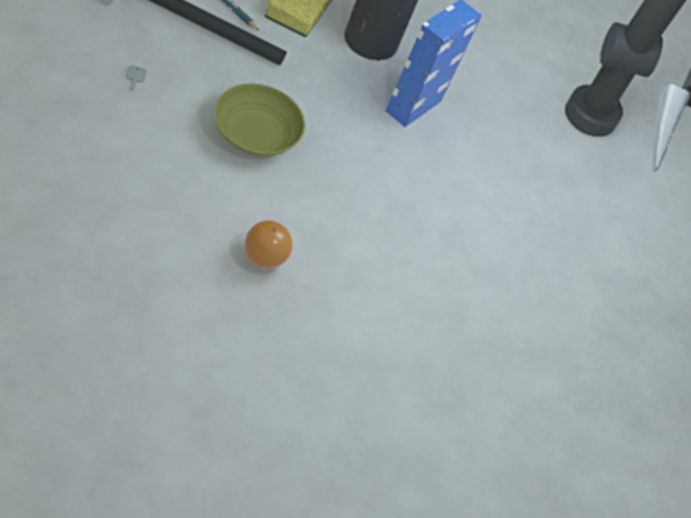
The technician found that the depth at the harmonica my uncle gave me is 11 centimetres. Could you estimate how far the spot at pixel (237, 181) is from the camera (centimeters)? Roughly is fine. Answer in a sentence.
Seen from the camera, the spot at pixel (237, 181) lies at a depth of 184 centimetres.
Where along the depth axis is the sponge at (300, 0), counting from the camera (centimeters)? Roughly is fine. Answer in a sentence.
The range from the camera to the sponge at (300, 0) is 204 centimetres.
